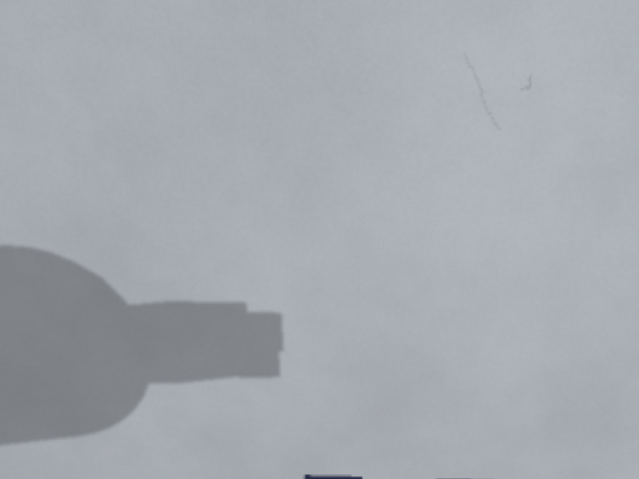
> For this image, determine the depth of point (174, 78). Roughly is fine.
~0.17 m.
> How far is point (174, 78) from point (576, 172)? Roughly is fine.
~0.1 m.
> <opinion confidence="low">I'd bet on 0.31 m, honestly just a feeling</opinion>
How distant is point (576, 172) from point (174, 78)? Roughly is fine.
~0.1 m.
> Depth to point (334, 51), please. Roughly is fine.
~0.16 m.
